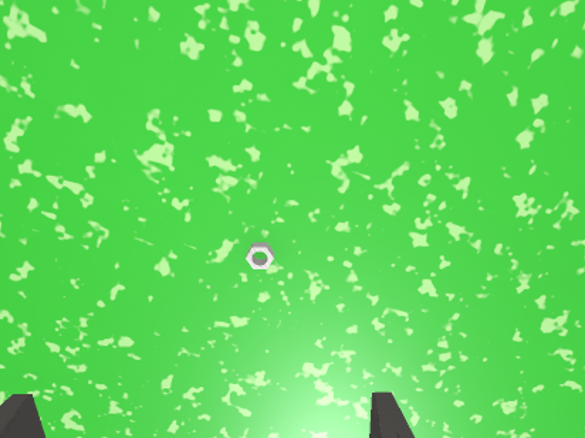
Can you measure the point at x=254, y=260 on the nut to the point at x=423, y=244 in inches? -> 2.7 in
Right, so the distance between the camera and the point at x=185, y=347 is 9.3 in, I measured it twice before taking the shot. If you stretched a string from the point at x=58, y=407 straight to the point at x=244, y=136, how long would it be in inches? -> 6.5 in
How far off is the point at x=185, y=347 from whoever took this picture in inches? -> 9.3 in
